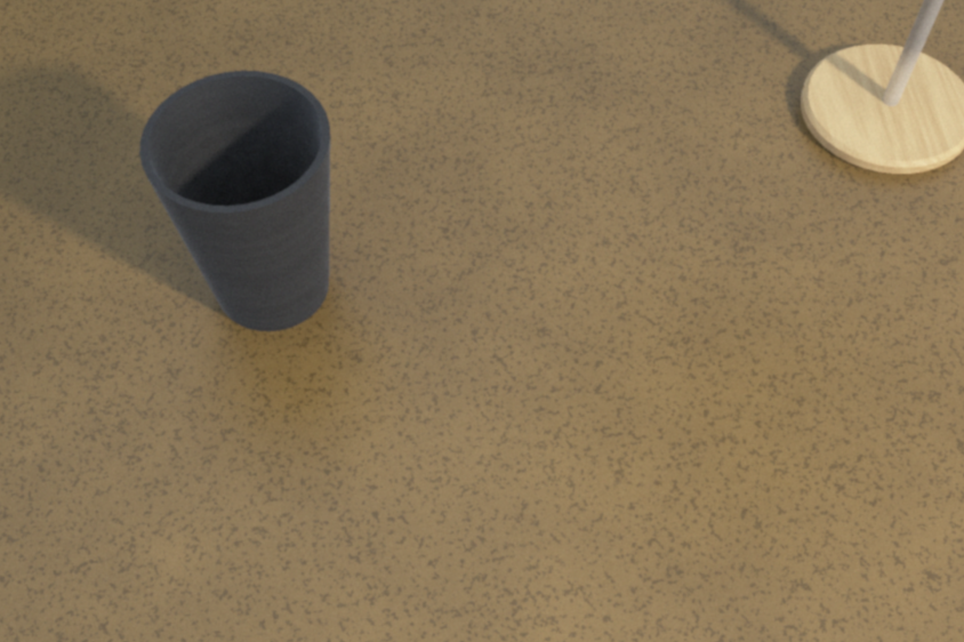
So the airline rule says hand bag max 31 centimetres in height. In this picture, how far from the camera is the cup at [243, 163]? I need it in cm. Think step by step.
Physical span ≈ 6.1 cm
Edge pixels: (160, 201), (329, 201)
Span in the image = 329 - 160 = 169 px
Focal length ≈ 1120 px
Depth = focal length · physical span / span in the image = 1120 · 6.1 / 169 = 40.4 cm
